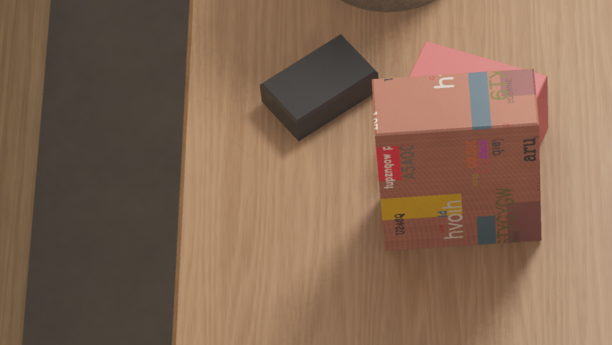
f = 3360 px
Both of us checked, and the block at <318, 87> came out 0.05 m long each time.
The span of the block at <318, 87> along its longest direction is 0.05 m.
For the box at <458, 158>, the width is 0.07 m.
